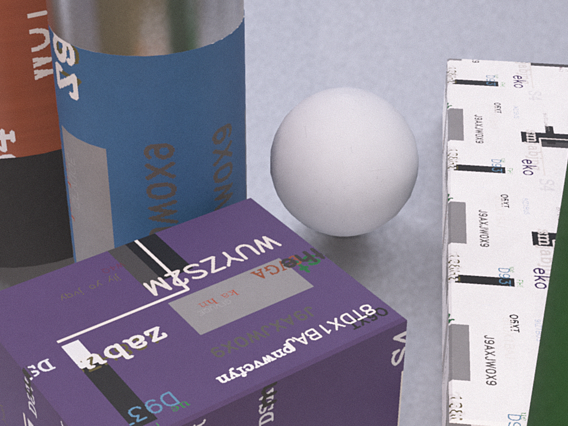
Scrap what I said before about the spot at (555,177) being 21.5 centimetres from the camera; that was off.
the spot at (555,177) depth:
38.4 centimetres
